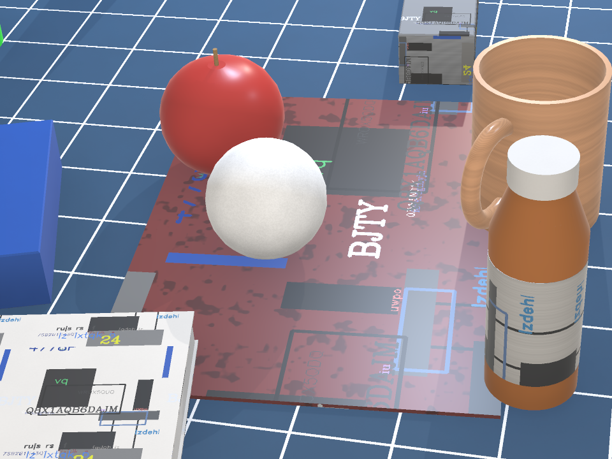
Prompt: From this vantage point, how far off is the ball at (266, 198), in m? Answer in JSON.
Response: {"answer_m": 0.679}

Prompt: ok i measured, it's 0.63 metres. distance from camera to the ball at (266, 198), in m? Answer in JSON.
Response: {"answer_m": 0.63}

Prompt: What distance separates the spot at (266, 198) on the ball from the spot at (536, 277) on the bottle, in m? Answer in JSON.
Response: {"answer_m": 0.152}

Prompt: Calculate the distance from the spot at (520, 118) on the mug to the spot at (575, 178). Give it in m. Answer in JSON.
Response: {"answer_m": 0.114}

